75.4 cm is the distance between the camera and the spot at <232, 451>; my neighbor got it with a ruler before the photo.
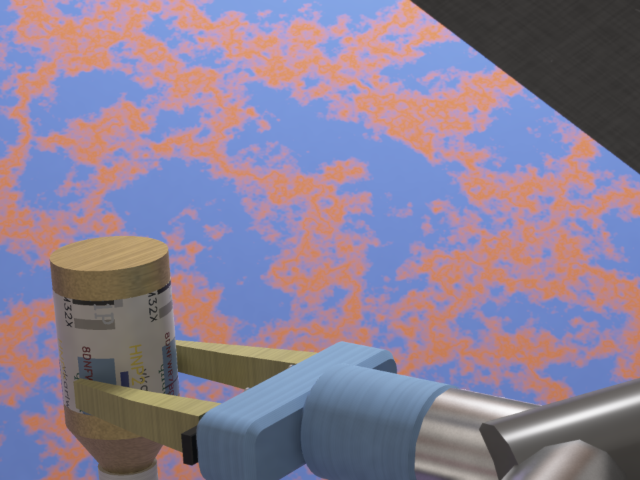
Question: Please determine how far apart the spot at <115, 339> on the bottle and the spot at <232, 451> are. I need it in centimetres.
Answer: 10.1 centimeters.

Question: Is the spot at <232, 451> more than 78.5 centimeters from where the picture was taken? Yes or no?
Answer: No.

